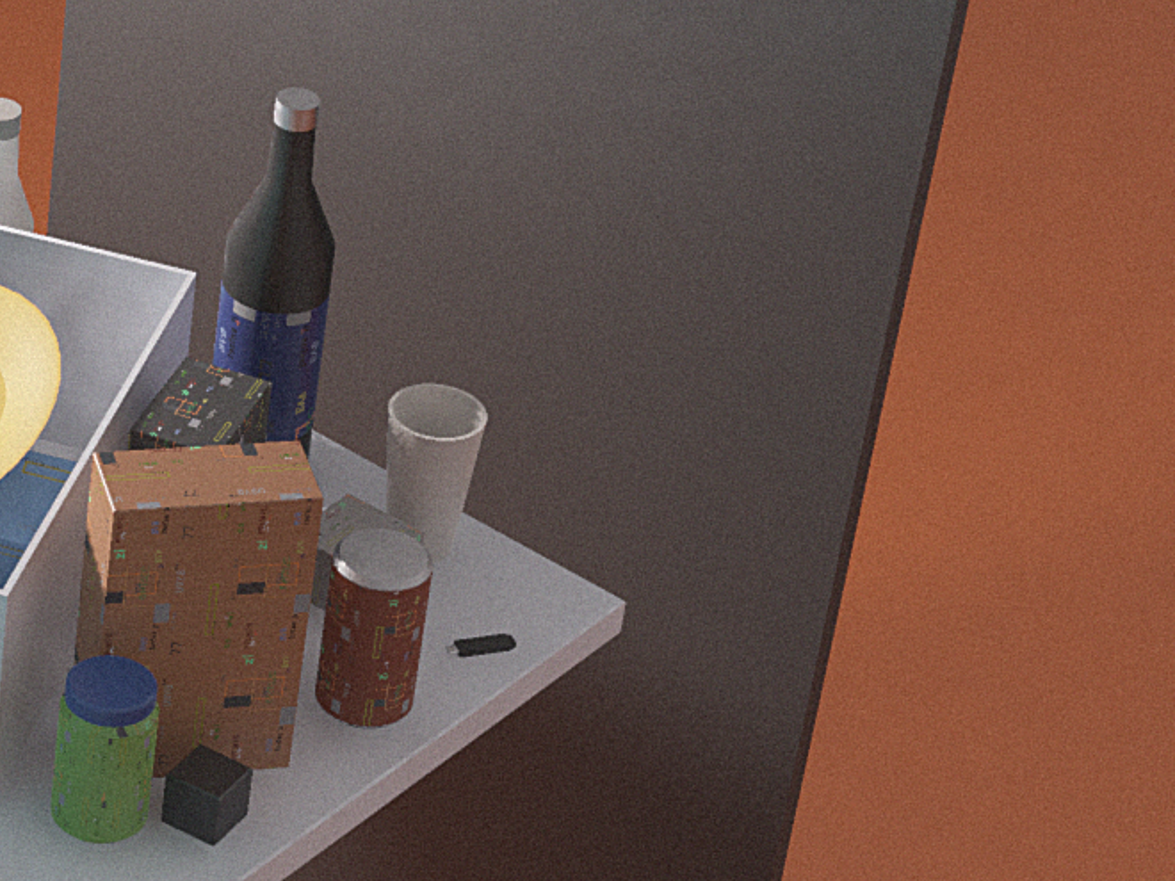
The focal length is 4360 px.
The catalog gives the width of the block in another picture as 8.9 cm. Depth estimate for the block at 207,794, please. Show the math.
Real span ≈ 6.0 cm
Edge pixels: (166, 774), (246, 814)
Apparent span = sqrt((246 - 166)^2 + (814 - 774)^2) = 89 px
Depth = focal length * real span / apparent span = 4360 * 6.0 / 89 = 293.9 cm
